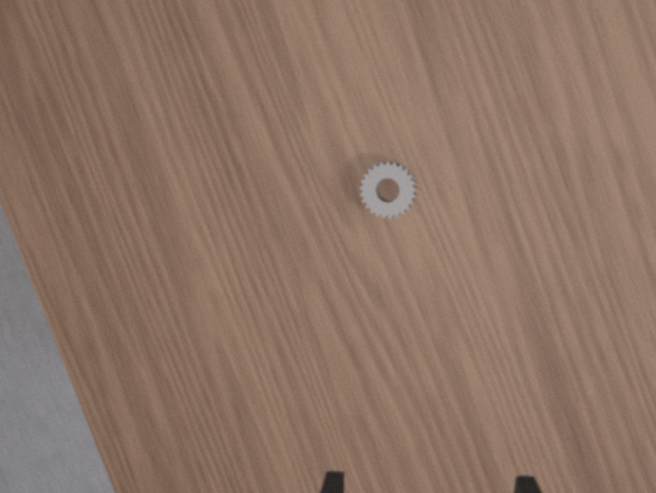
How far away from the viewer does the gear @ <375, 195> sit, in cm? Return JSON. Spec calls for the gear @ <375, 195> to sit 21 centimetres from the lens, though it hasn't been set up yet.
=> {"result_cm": 27.1}
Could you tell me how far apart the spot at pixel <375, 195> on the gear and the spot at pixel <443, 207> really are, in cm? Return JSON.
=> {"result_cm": 3.4}
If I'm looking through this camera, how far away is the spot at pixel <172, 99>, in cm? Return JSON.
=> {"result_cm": 30.2}
